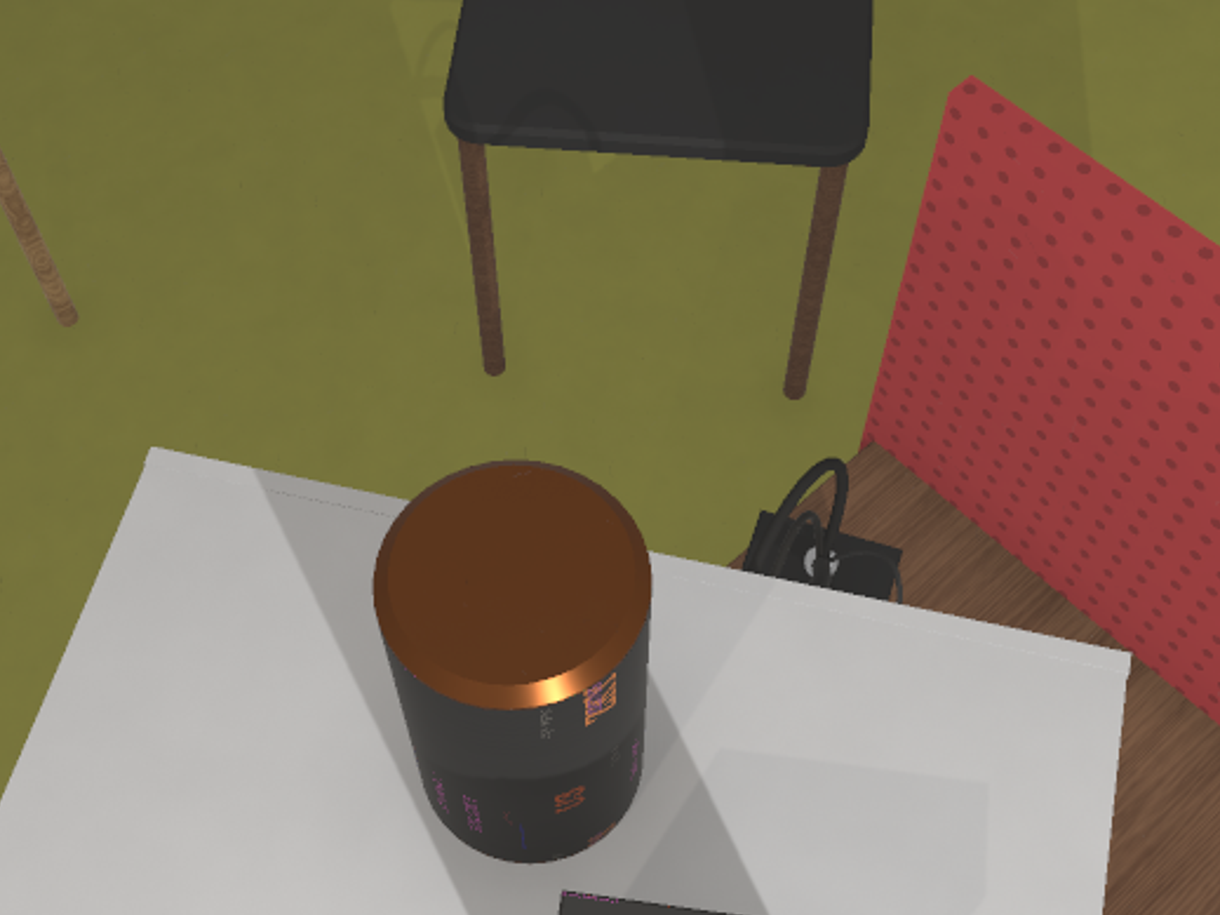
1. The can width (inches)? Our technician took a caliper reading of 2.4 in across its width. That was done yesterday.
2.4
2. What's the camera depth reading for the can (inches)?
14.6
